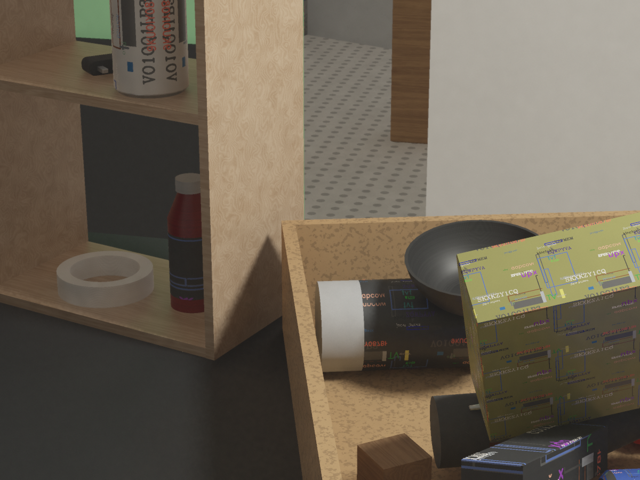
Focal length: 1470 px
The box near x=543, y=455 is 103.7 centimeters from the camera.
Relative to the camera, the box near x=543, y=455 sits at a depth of 103.7 centimeters.
